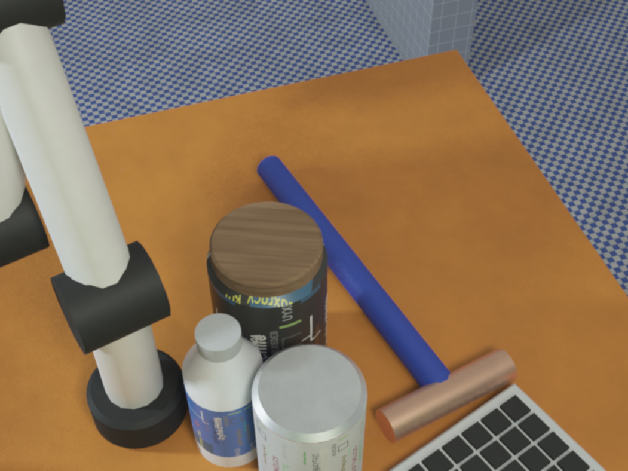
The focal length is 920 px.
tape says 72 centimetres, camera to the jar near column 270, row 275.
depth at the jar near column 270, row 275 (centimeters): 72
